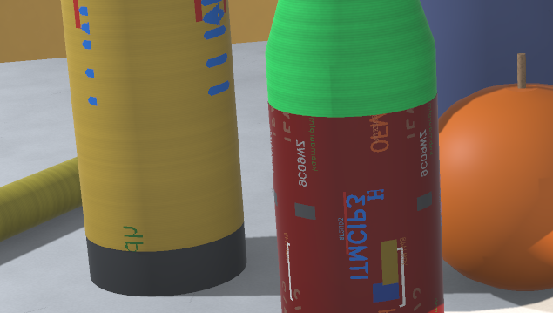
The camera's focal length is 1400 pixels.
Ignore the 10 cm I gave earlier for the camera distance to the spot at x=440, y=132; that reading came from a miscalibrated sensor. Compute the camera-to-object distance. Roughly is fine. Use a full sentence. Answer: The camera is separated from the spot at x=440, y=132 by 41 cm.
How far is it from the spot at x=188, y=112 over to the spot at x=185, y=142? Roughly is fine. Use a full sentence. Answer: In the real scene, the spot at x=188, y=112 and the spot at x=185, y=142 are separated by 1 cm, point to point.
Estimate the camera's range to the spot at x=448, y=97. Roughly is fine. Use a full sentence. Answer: The spot at x=448, y=97 has a depth from the camera of 48 cm.
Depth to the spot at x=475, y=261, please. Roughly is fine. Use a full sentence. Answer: The spot at x=475, y=261 is at a depth of 40 cm.
